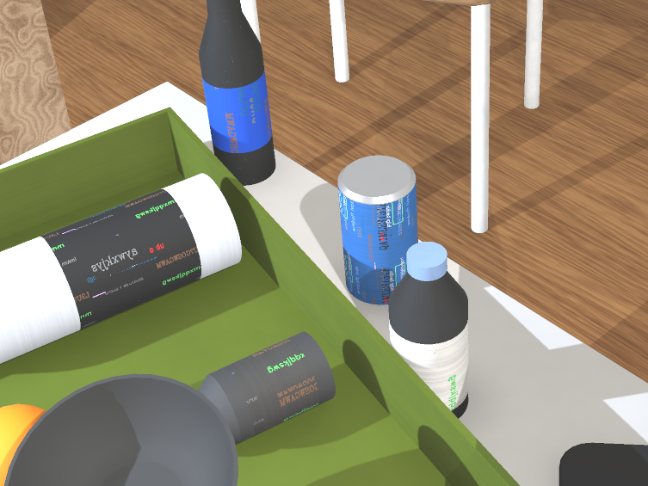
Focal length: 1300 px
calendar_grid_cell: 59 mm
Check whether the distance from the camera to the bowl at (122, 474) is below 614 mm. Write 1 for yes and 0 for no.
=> 0
